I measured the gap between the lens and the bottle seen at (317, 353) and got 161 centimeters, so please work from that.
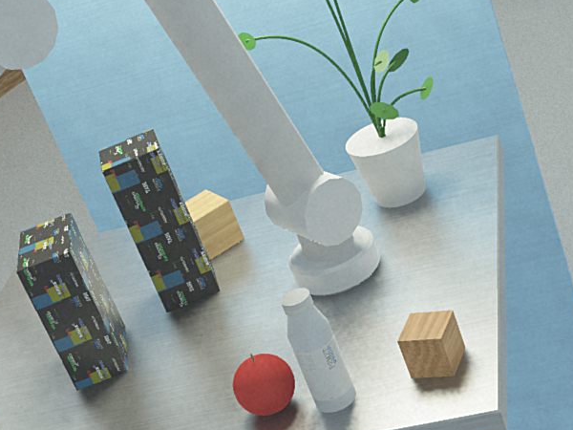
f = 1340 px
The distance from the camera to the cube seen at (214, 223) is 210 centimeters.
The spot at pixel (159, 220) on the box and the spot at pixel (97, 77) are 69 centimeters apart.
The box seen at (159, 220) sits 195 centimeters from the camera.
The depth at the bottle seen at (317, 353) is 161 centimeters.
